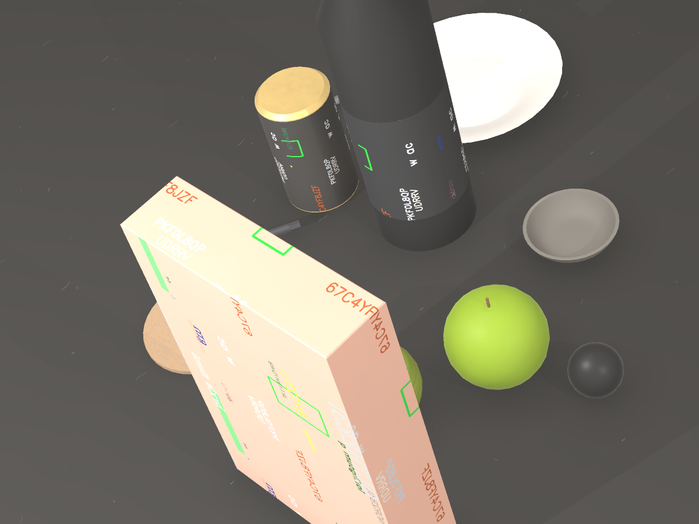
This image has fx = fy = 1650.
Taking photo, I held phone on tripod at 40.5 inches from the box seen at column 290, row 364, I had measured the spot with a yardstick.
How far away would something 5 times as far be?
202.5 inches.
